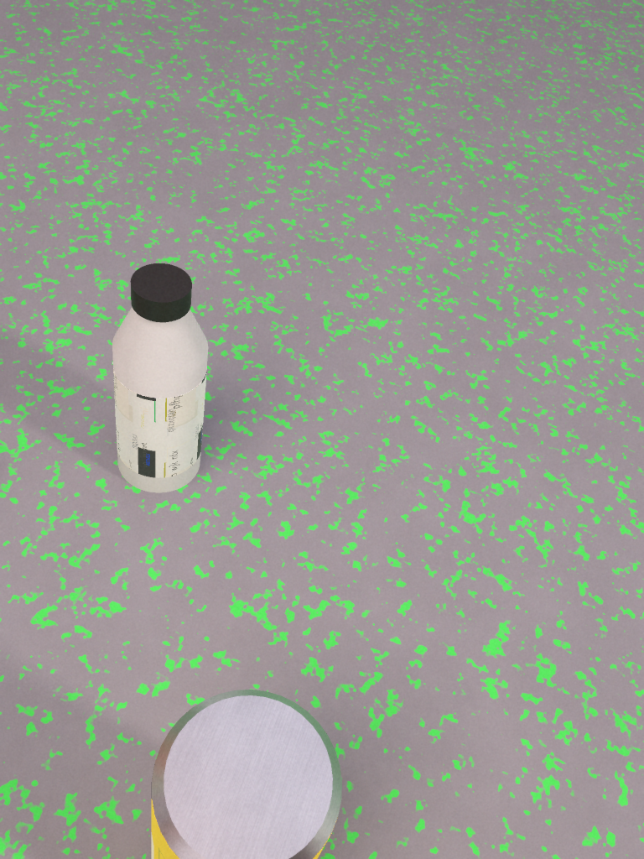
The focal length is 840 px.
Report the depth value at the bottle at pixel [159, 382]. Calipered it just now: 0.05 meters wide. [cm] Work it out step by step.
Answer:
Real size ≈ 5.0 cm, as given
Edge pixels: (114, 377), (205, 377)
Size in the image = 205 - 114 = 91 px
Depth = focal length · real size / size in the image = 840 · 5.0 / 91 = 46.2 cm
